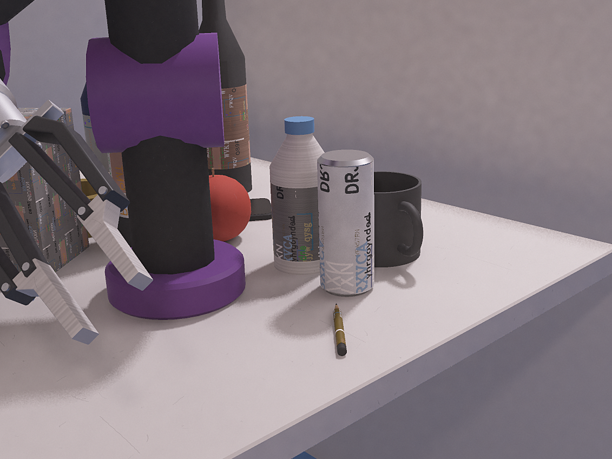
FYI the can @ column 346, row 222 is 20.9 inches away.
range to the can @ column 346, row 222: 20.9 inches
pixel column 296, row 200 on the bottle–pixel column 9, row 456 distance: 10.7 inches
